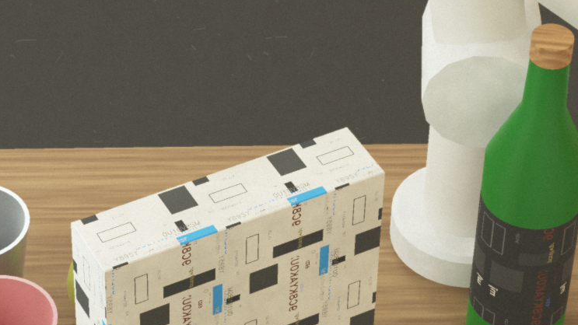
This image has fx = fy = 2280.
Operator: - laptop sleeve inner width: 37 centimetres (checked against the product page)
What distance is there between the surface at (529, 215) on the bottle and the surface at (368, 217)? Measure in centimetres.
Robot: 16 centimetres
